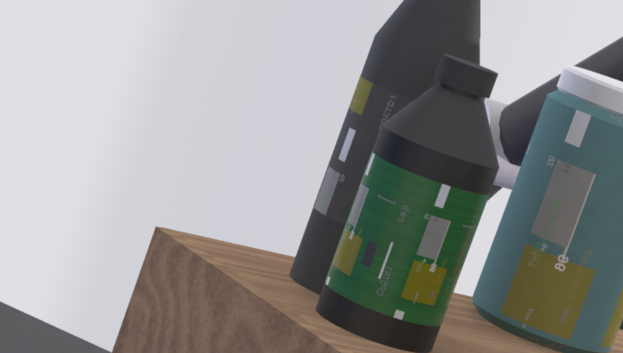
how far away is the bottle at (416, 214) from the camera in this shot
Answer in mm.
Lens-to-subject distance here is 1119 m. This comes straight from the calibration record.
It looks closer to 1119 millimeters, so I'd double-check that 1119 m.
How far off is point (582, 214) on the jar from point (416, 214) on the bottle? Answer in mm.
178 millimeters
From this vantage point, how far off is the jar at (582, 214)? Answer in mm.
1266 millimeters
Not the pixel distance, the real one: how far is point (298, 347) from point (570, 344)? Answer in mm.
235 millimeters
